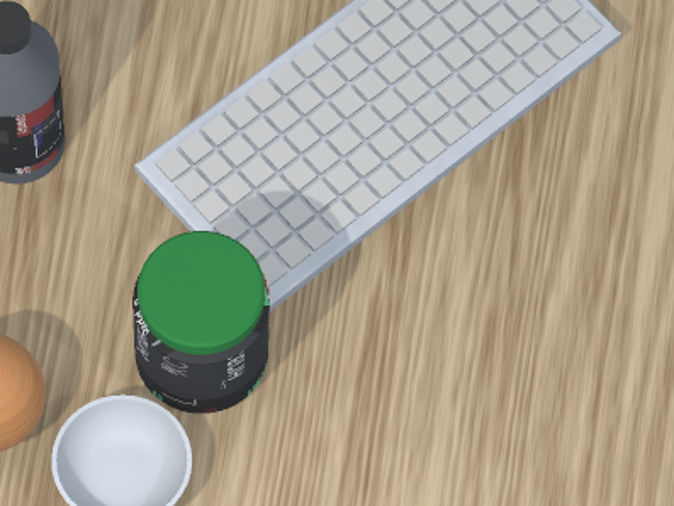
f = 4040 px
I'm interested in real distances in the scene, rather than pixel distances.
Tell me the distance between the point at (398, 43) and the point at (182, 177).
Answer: approximately 0.17 meters
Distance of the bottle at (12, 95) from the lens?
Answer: approximately 2.46 meters
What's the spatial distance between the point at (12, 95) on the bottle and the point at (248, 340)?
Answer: approximately 0.21 meters
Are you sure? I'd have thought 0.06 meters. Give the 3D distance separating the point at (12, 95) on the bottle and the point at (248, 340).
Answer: approximately 0.21 meters
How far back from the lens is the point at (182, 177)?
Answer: approximately 2.56 meters
